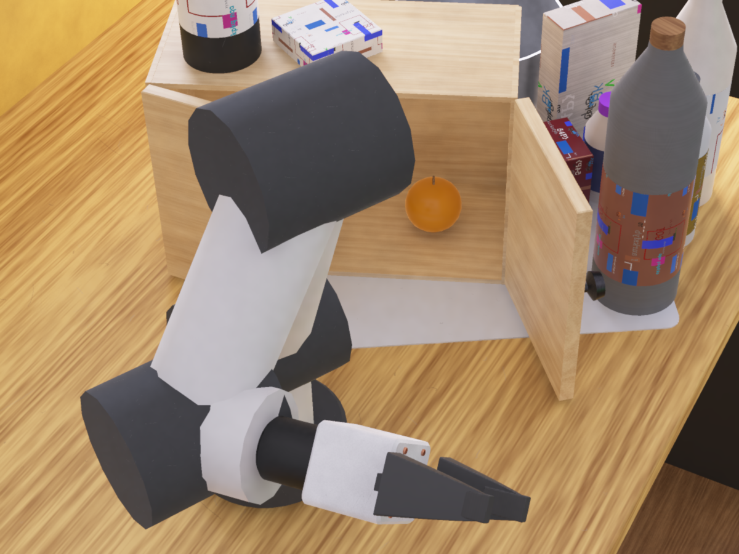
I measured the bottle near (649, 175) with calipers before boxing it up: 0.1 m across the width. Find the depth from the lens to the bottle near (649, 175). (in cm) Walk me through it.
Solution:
Real span = 10.0 cm (given)
Opposite edges: (603, 158), (696, 173)
Span in the image = sqrt((696 - 603)**2 + (173 - 158)**2) = 94 px
Focal length ~ 1480 px
Distance from the camera = focal length * real span / span in the image = 1480 * 10.0 / 94 = 157.4 cm
